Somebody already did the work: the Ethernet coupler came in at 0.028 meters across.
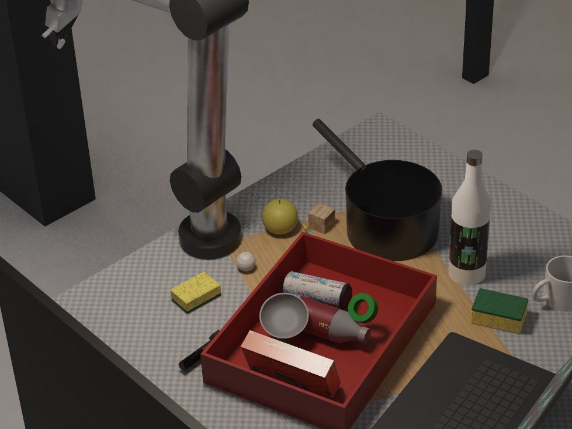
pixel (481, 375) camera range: 2.71 meters.
